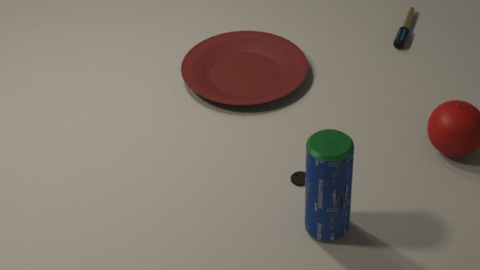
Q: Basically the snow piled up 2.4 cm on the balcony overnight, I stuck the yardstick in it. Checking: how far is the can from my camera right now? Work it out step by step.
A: Real span: about 5.2 cm
Edge pixels: (305, 184), (352, 185)
Apparent span = sqrt((352 - 305)^2 + (185 - 184)^2) = 47 px
Focal length: about 900 px
Distance from the camera = focal length * real span / apparent span = 900 * 5.2 / 47 = 99.6 cm
